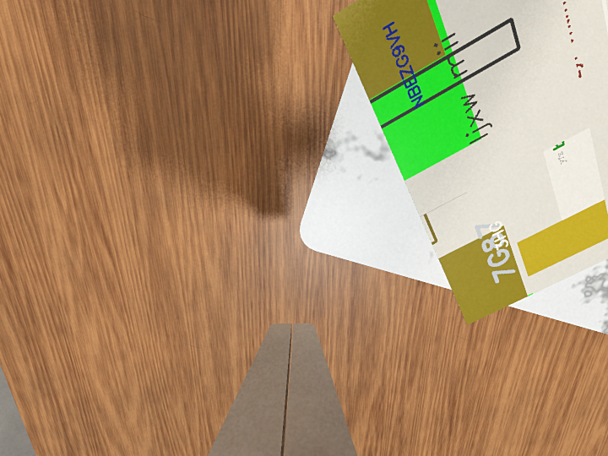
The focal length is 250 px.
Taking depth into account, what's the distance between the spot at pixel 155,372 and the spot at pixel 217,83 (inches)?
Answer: 7.7
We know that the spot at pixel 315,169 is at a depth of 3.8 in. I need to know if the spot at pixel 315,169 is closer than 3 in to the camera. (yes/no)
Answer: No
